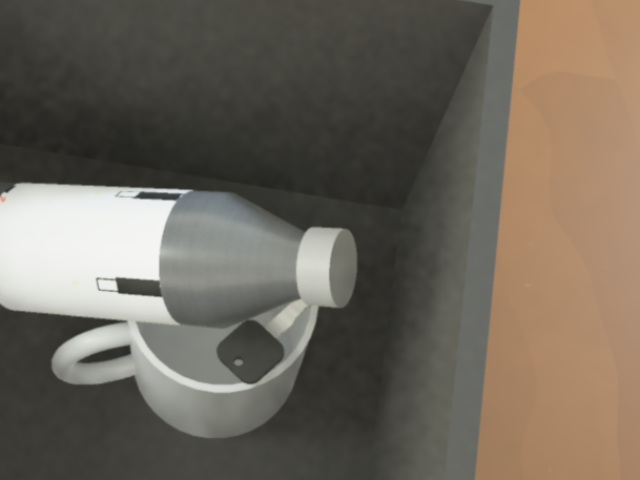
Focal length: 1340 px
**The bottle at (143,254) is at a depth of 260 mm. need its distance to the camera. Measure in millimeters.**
260 mm

